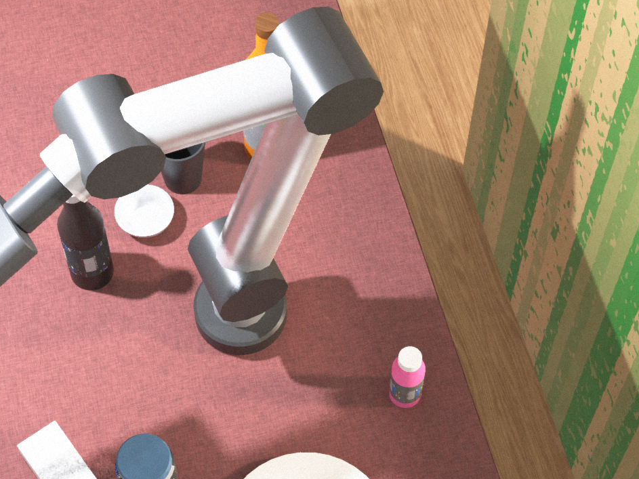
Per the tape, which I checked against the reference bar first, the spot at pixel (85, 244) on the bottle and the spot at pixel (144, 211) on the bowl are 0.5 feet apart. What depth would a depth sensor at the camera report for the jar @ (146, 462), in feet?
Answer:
approximately 5.3 feet
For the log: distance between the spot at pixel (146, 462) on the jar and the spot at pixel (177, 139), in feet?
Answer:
approximately 1.2 feet
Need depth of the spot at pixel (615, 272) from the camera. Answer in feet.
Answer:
approximately 6.8 feet
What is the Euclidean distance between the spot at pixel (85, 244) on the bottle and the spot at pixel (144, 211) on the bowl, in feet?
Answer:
0.5 feet
